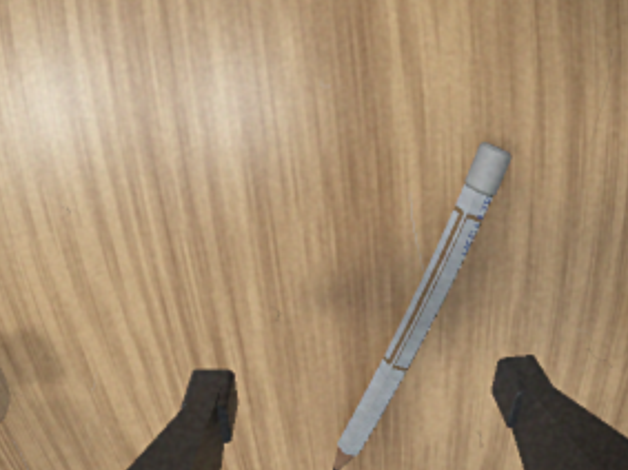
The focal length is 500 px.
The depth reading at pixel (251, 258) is 0.156 m.
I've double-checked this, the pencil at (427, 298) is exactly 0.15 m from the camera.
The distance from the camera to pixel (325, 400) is 0.177 m.
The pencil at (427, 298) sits 0.15 m from the camera.
